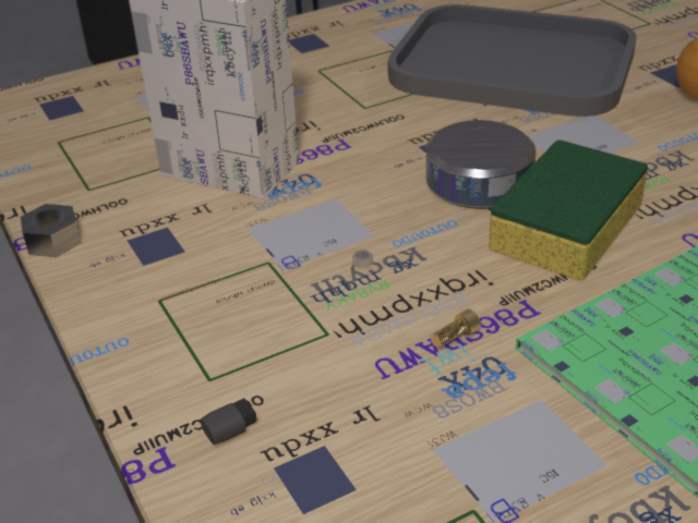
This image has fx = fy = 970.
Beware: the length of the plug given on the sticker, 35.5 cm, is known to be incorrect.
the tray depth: 94.2 cm
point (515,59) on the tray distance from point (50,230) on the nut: 48 cm
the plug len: 3 cm
